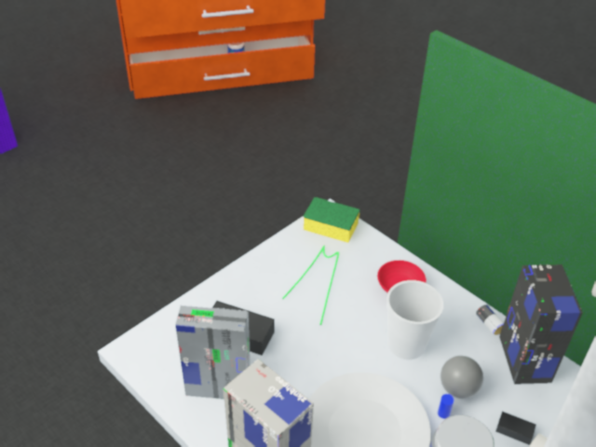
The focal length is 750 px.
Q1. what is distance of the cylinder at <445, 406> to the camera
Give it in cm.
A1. ~112.8cm.

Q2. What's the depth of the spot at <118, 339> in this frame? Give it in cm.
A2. ~124.9cm.

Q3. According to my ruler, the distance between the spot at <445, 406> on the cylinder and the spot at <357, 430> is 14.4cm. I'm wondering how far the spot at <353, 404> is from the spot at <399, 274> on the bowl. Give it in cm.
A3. ~30.4cm.

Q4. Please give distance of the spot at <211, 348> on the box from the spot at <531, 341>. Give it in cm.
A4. ~49.5cm.

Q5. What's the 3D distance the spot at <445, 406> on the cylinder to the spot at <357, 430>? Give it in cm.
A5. 14.4cm.

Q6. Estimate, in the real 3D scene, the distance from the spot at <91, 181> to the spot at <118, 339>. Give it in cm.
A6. ~138cm.

